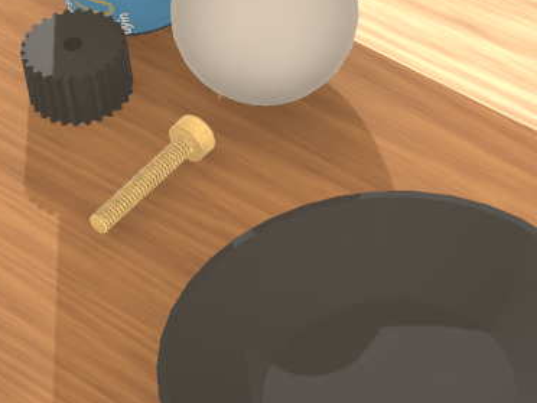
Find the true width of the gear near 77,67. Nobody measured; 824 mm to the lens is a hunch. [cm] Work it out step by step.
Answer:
Distance from the camera ≈ 97.3 cm
Edges: (24, 77), (128, 58)
Span in pixels = √((128 − 24)² + (77 − 58)²) = 106 px
Focal length ≈ 2730 px
Physical span = distance from the camera × span in pixels / focal length = 97.3 × 106 / 2730 = 3.8 cm
